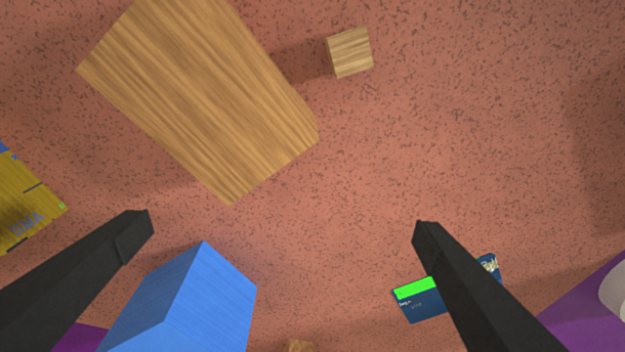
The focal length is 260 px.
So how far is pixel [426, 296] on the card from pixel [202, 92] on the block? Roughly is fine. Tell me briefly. Roughly 23 centimetres in a straight line.
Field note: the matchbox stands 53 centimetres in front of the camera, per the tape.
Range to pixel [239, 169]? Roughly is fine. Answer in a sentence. I'd say 12 centimetres.
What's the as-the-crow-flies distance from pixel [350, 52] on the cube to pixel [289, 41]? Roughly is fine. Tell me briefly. Roughly 3 centimetres.
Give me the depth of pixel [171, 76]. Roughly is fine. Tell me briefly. 10 centimetres from the camera.
